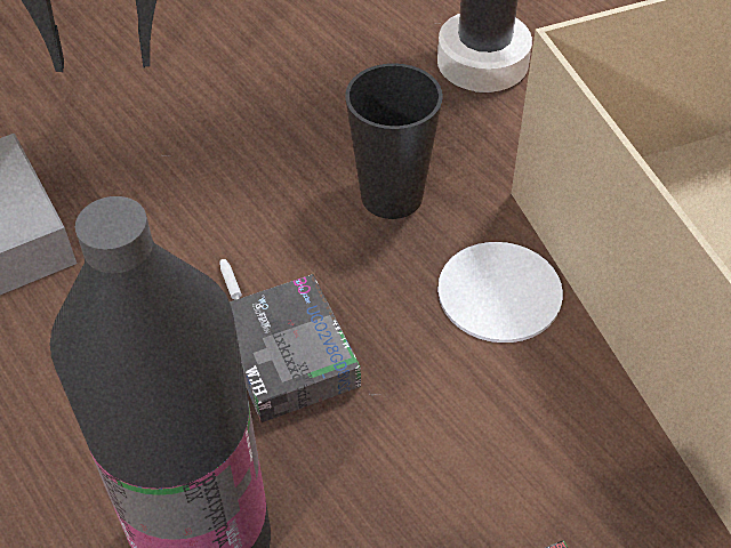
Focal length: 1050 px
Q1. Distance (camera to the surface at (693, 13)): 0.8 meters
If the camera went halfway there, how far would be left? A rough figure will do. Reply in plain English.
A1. That would be 0.4 meters.

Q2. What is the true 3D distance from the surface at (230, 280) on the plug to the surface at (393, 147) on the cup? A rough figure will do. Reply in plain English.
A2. The surface at (230, 280) on the plug and the surface at (393, 147) on the cup are 0.16 meters apart.

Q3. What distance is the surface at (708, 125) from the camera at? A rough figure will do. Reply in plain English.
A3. The depth of the surface at (708, 125) is 0.91 meters.

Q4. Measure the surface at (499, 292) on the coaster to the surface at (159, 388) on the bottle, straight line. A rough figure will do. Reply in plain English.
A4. A string stretched from the surface at (499, 292) on the coaster to the surface at (159, 388) on the bottle would measure 0.39 meters.

